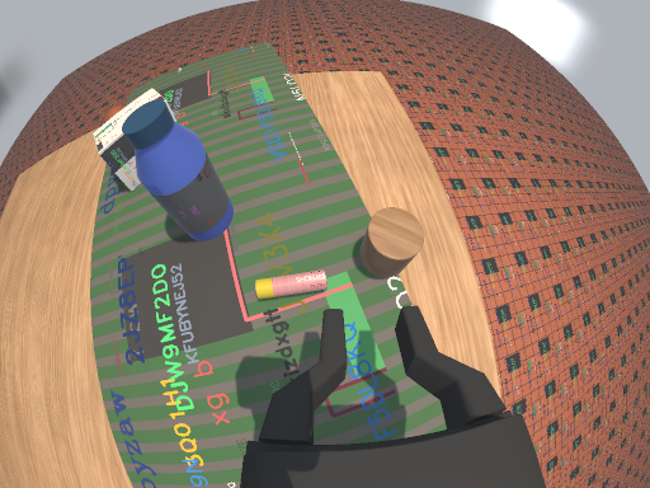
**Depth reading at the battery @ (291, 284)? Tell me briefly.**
Roughly 173 mm.

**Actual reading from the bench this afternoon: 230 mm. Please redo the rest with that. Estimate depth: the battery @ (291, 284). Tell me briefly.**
230 mm, as you mentioned.

